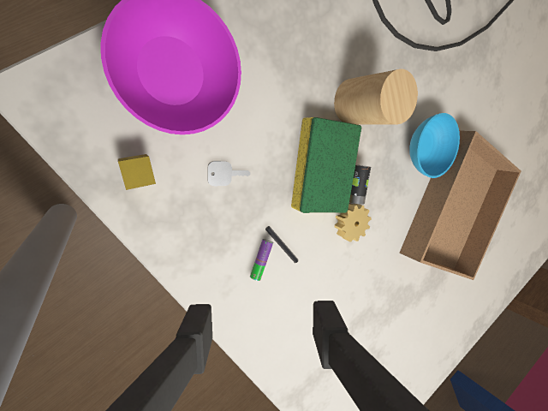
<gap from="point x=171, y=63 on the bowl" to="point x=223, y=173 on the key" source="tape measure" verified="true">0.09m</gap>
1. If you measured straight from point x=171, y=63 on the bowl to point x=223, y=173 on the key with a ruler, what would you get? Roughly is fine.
0.09m.
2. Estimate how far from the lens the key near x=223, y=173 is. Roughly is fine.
Around 0.25m.
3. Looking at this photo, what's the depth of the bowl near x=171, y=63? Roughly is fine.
Around 0.22m.
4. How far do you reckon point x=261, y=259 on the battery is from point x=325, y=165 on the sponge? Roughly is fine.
Around 0.11m.
